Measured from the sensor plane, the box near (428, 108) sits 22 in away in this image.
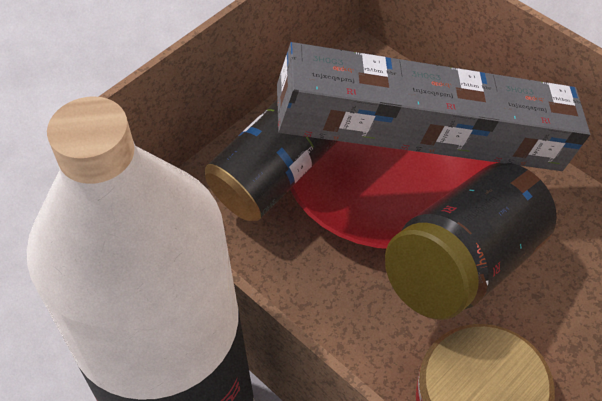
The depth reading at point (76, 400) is 24 in.
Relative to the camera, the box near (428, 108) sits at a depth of 22 in.
